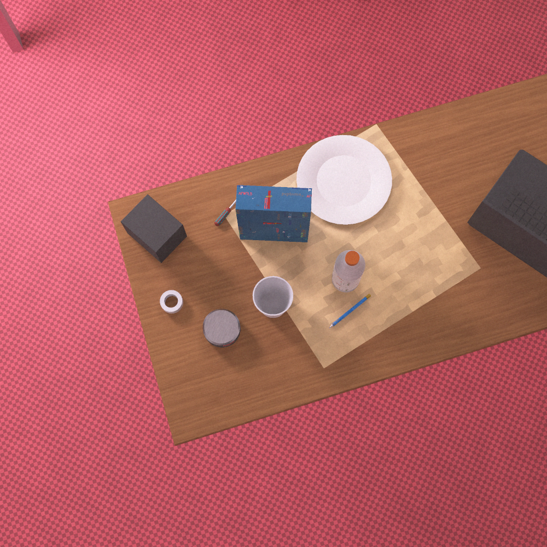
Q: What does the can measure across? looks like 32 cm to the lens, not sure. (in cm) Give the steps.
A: Distance from the camera ≈ 183.7 cm
Endpoints: (205, 336), (238, 319)
Size in pixels = √((238 − 205)² + (336 − 319)²) = 37 px
Focal length ≈ 810 px
Actual size = distance from the camera × size in pixels / focal length = 183.7 × 37 / 810 = 8.4 cm
